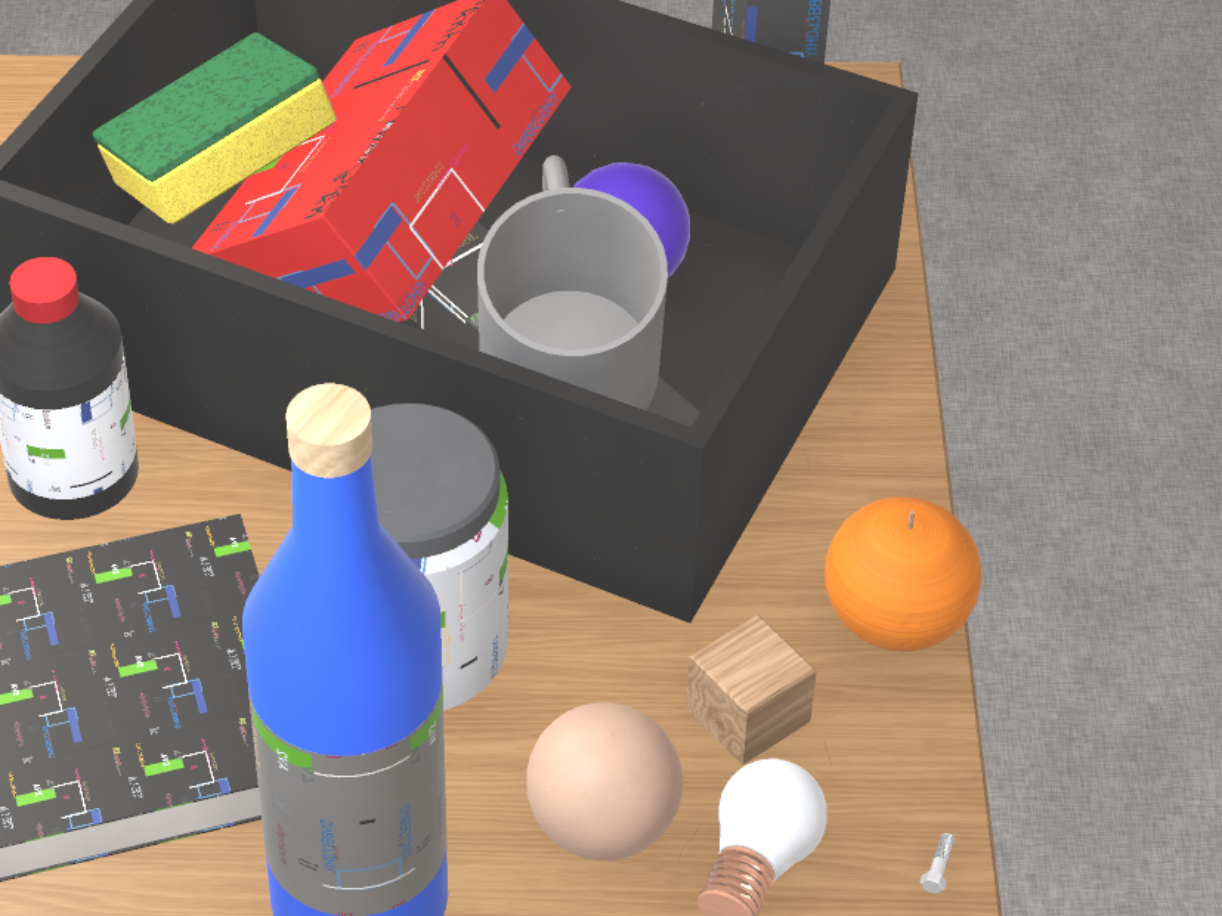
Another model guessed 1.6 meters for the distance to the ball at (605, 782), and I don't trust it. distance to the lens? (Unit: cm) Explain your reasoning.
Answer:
Actual span: about 6.5 cm
Edge pixels: (548, 726), (659, 836)
Apparent span = sqrt((659 - 548)^2 + (836 - 726)^2) = 156 px
Focal length: about 2960 px
Depth = focal length * actual span / apparent span = 2960 * 6.5 / 156 = 123.3 cm
